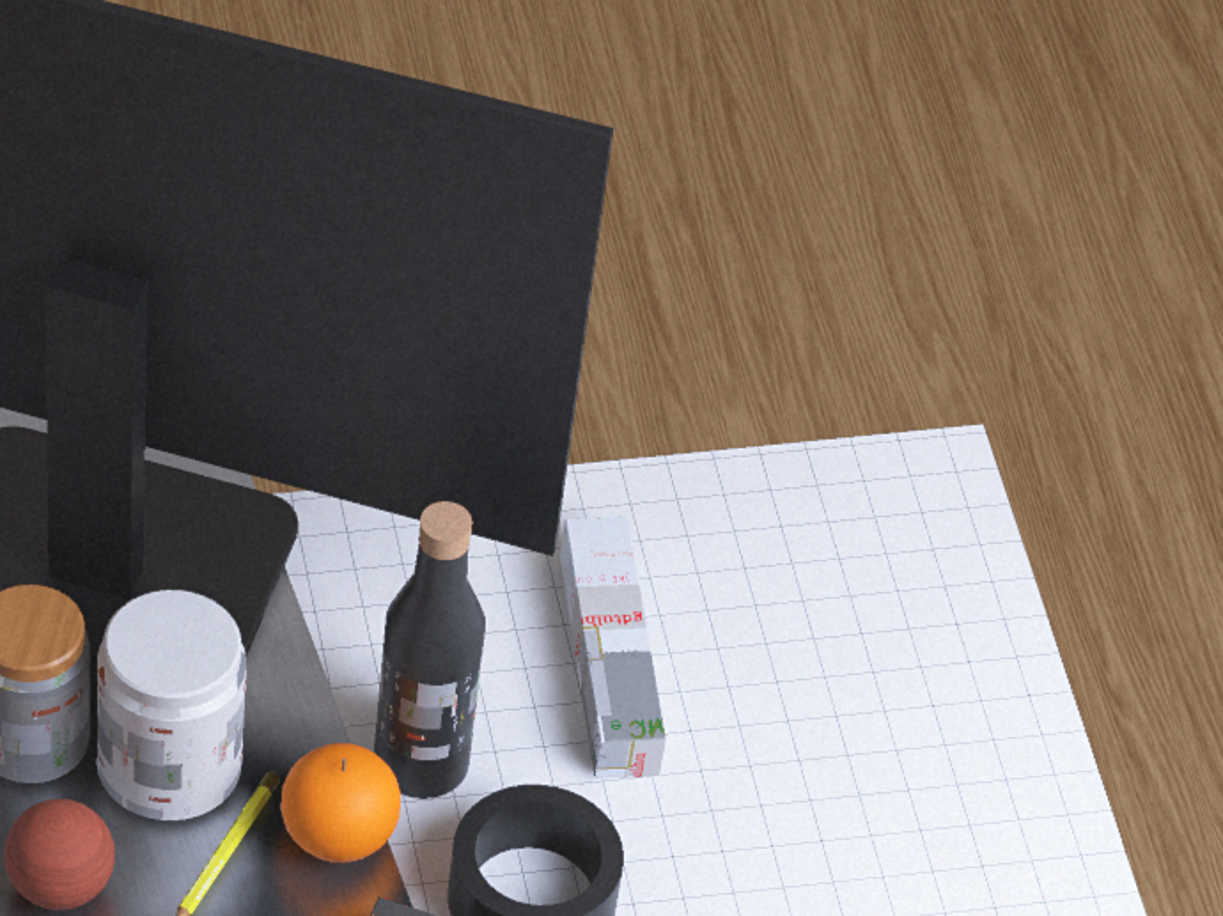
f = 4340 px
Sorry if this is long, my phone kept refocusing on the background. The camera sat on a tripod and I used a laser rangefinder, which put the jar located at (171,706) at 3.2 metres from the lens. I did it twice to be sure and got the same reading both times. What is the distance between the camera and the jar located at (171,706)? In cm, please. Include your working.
Distance from the camera ≈ 320.0 cm (from the question)
So the depth is 320.0 cm.
